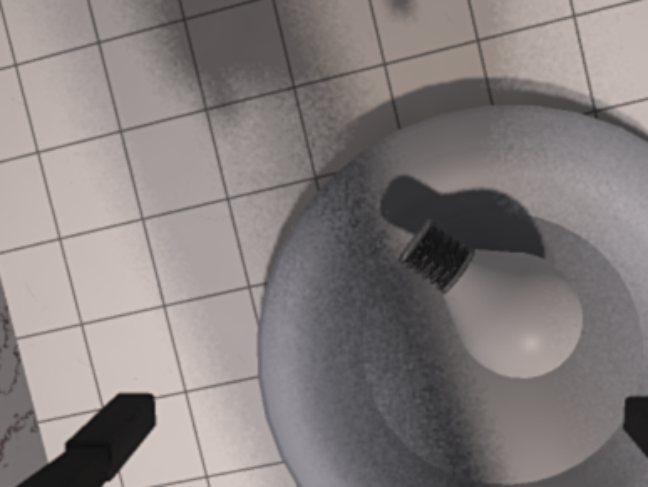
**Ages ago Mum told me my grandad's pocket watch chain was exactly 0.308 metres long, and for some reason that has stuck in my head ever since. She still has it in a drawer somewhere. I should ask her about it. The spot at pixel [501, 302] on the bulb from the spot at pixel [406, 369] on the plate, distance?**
approximately 0.085 metres

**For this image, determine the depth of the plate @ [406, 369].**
approximately 0.29 metres

